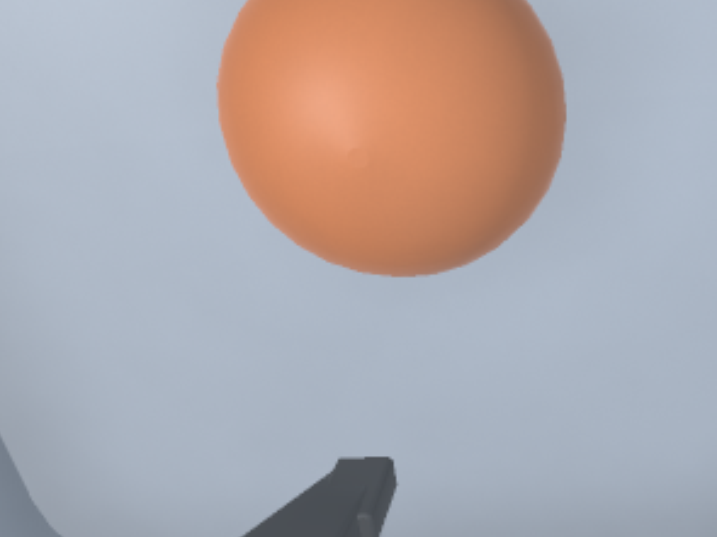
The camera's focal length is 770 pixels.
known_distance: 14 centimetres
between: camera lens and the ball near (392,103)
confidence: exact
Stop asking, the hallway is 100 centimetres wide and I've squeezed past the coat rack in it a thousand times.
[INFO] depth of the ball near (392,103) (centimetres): 14
